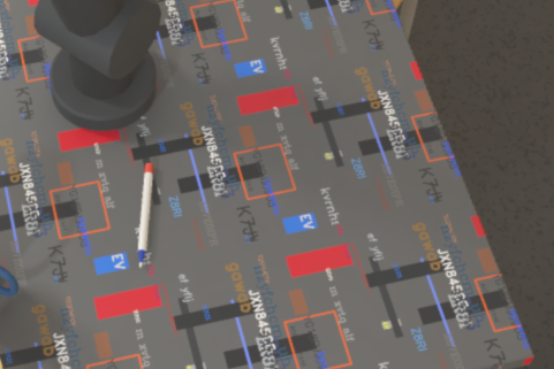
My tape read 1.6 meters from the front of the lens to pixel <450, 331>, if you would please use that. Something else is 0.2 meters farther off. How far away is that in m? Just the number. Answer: 1.8
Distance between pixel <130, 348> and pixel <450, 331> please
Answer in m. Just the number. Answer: 0.4
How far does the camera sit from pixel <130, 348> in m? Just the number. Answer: 1.6
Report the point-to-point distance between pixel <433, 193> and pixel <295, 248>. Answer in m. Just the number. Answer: 0.2
